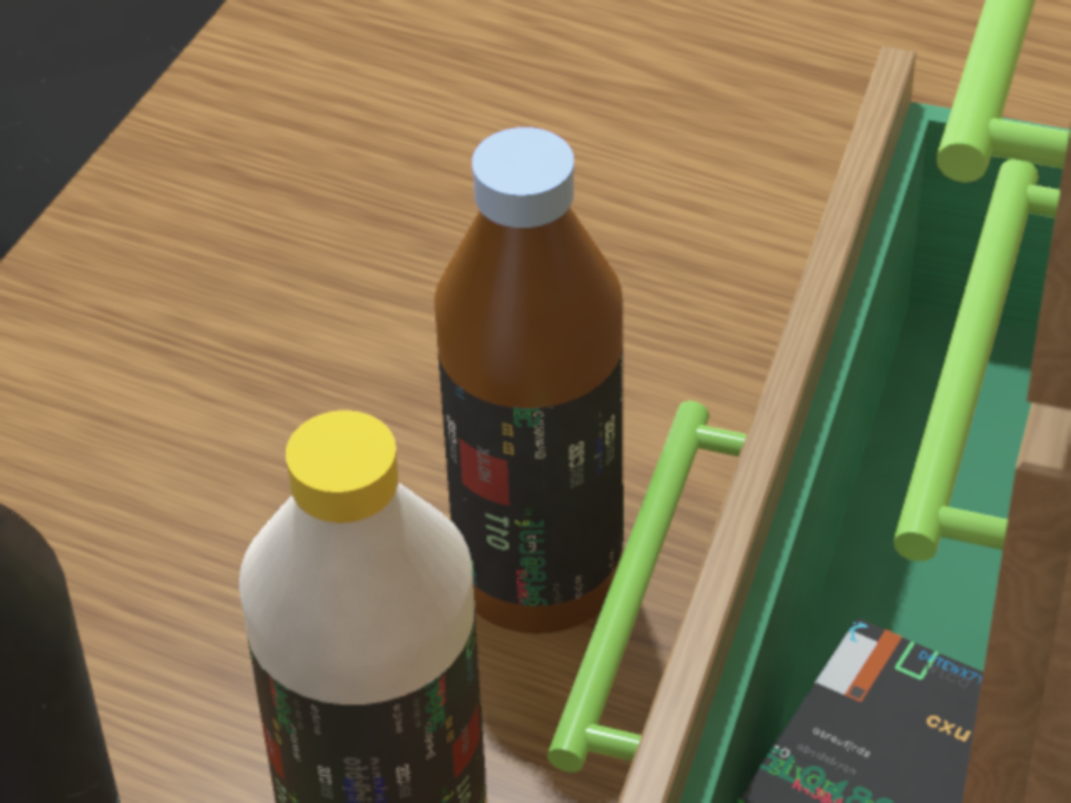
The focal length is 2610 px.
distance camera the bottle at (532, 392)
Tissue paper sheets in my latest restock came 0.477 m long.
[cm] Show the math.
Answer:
Actual size: about 5.8 cm
Opposite edges: (440, 383), (624, 377)
Apparent size = sqrt((624 - 440)^2 + (383 - 377)^2) = 184 px
Depth = focal length * actual size / apparent size = 2610 * 5.8 / 184 = 82.3 cm
